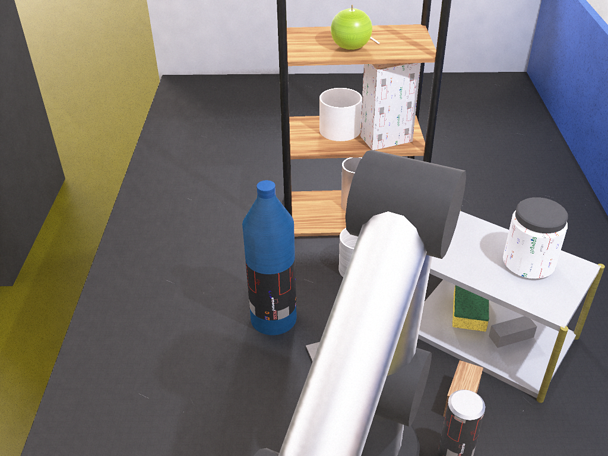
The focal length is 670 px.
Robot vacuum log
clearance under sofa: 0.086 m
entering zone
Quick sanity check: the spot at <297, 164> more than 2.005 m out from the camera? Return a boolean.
False
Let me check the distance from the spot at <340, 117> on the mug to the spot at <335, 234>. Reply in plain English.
I'd say 0.268 m.
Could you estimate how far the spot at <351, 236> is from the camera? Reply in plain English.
Estimated at 1.384 m.
